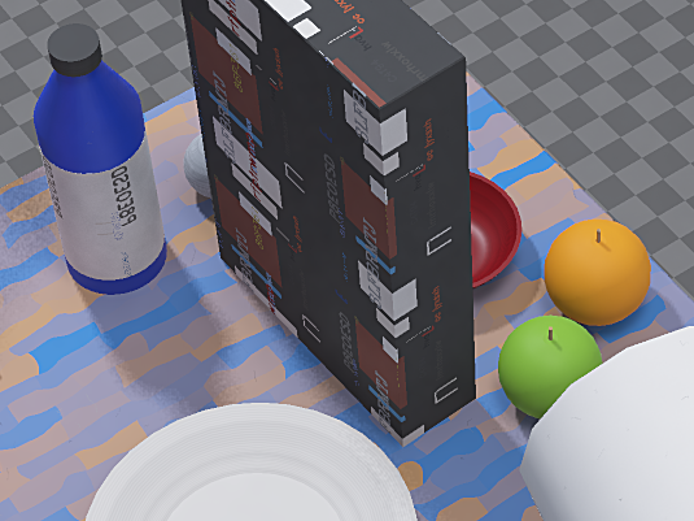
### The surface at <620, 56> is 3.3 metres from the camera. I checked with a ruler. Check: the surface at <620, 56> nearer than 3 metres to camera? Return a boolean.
false

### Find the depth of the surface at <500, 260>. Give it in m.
2 metres

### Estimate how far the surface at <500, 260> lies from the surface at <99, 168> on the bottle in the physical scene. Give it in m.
0.3 metres

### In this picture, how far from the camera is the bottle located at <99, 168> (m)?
1.9 metres

